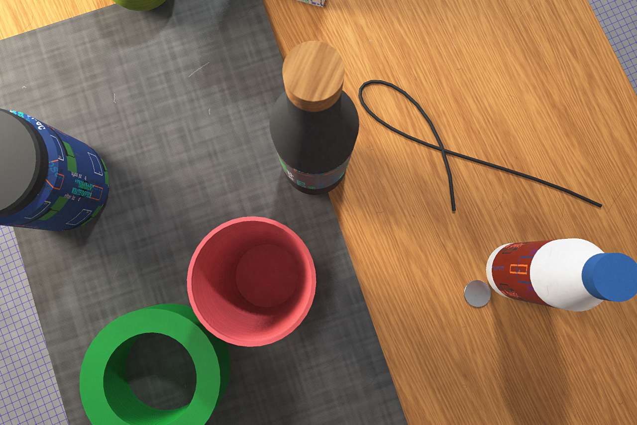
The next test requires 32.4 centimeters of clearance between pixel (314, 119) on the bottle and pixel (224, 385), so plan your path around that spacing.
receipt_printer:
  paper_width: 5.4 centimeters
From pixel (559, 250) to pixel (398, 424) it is 21.5 centimeters.
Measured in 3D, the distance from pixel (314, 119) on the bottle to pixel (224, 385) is 26.6 centimeters.
